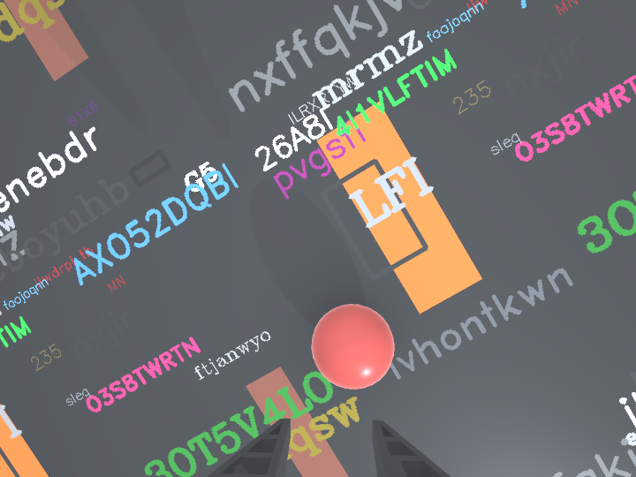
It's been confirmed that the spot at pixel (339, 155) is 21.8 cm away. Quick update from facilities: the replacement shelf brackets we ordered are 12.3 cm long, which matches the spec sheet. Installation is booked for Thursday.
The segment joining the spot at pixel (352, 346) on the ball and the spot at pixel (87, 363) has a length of 16.3 cm.
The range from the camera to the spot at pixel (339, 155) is 21.8 cm.
